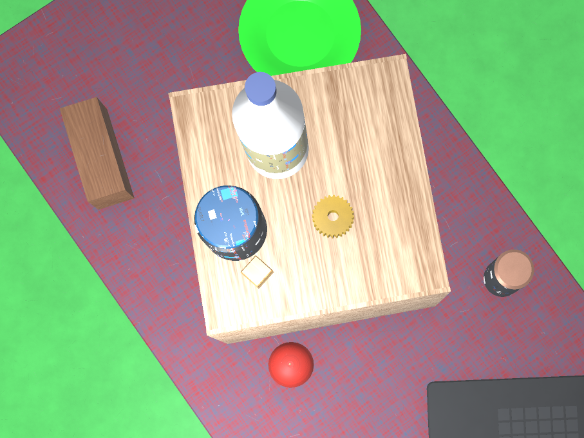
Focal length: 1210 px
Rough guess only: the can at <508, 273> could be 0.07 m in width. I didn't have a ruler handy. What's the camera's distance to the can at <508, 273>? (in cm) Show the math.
Real size: about 5.1 cm
Endpoints: (495, 258), (521, 288)
Size in the image = sqrt((521 - 495)^2 + (288 - 258)^2) = 40 px
Distance = focal length * real size / size in the image = 1210 * 5.1 / 40 = 154.3 cm
